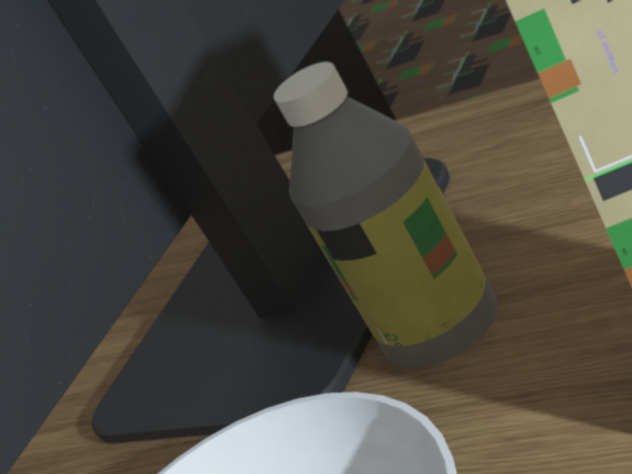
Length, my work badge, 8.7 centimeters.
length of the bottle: 15.2 centimeters
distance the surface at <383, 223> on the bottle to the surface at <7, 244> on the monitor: 16.7 centimeters
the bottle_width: 6.1 centimeters
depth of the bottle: 54.6 centimeters
